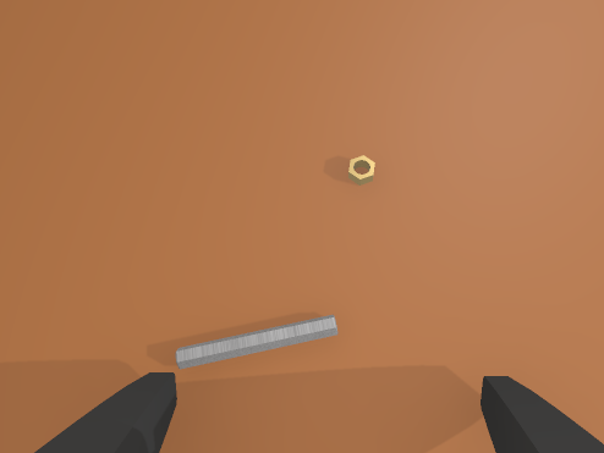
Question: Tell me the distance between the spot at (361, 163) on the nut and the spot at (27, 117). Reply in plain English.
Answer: roughly 14.5 cm

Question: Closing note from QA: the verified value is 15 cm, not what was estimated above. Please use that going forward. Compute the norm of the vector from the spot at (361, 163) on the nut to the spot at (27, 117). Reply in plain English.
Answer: I'll go with the given 15 cm.

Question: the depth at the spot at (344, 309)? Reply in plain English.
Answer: That's 17.8 cm.

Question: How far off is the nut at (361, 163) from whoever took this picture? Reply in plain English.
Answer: The camera is 20 cm from the nut at (361, 163).

